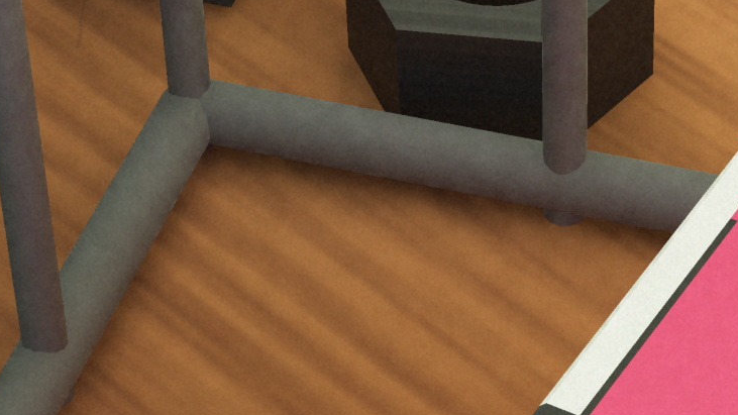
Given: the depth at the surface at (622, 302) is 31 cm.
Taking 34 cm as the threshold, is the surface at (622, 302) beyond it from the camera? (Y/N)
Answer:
N.
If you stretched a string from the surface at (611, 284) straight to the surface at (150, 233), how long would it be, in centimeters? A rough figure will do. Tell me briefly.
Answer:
5 cm
